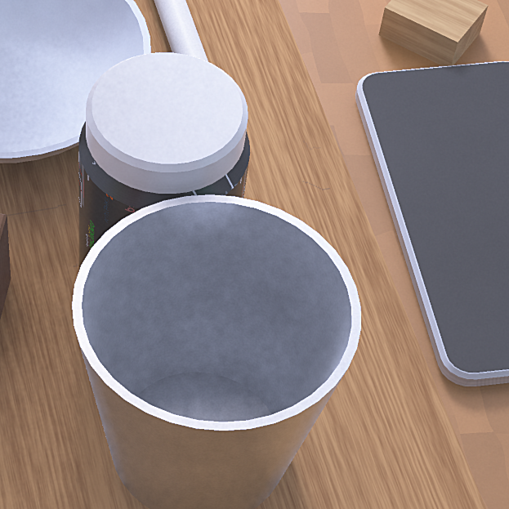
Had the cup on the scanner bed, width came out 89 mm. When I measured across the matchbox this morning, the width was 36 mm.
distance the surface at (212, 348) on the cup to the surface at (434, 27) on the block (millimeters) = 199
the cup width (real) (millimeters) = 89
